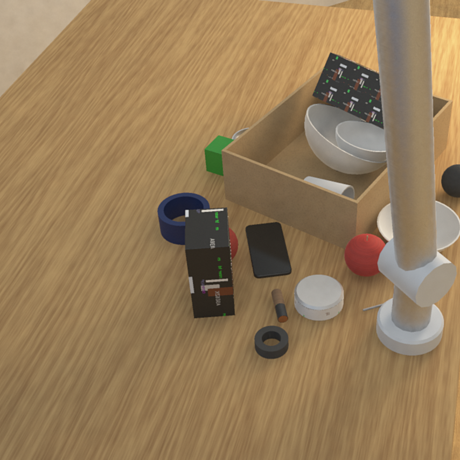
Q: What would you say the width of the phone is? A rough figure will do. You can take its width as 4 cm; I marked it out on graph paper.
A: 4 cm
